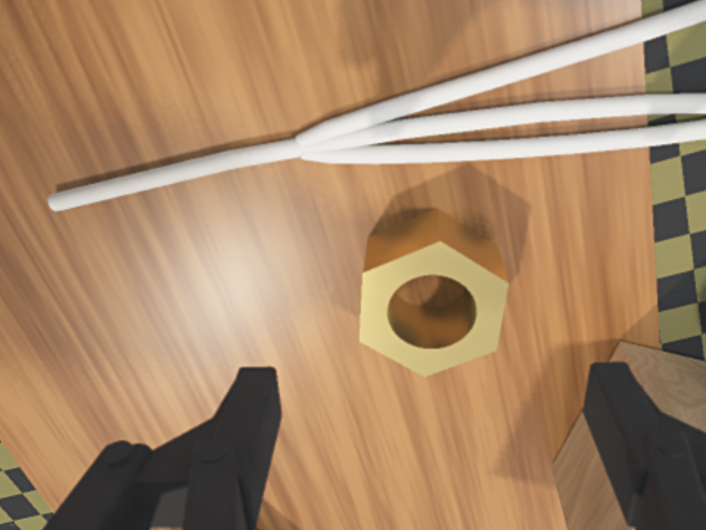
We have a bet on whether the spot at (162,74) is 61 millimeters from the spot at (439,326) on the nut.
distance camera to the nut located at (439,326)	177 millimeters
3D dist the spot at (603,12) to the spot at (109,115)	130 millimeters
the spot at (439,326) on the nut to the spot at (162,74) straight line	103 millimeters
